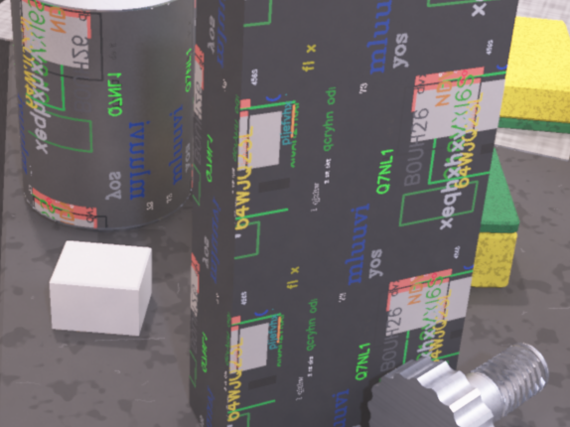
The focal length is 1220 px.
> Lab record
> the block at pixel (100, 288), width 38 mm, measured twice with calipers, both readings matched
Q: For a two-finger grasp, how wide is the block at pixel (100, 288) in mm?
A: You said it's 38 mm.
